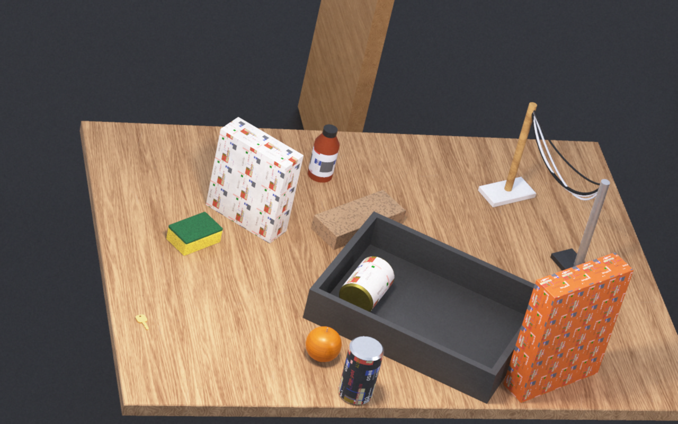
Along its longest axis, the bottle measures 13 cm.
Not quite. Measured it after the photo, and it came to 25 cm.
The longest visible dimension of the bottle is 25 cm.
